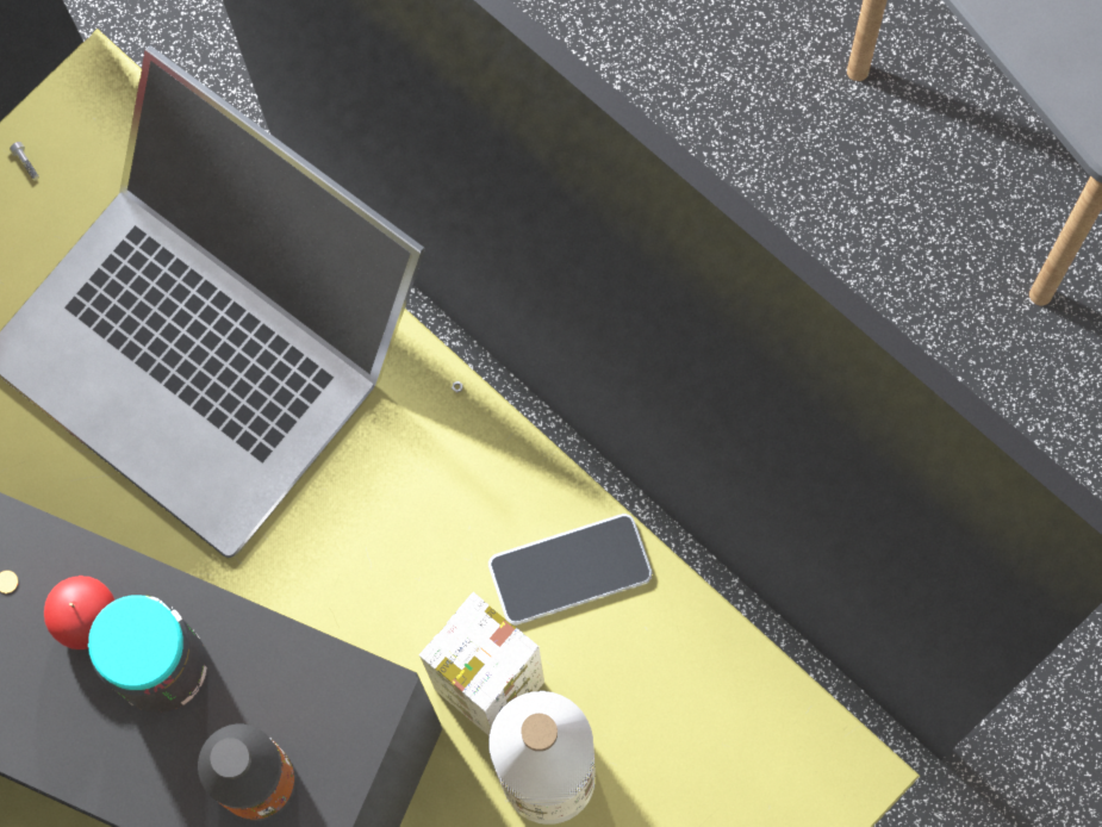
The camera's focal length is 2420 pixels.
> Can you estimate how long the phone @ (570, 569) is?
~0.14 metres
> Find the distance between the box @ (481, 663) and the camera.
~2.11 metres
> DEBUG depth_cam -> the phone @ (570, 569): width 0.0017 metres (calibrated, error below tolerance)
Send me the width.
I think there's been a mix-up: it looks like 0.07 metres, not 0.0017 metres.
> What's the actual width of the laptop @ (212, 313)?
~0.34 metres
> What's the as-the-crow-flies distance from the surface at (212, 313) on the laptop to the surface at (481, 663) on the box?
~0.51 metres
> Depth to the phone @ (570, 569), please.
~2.31 metres
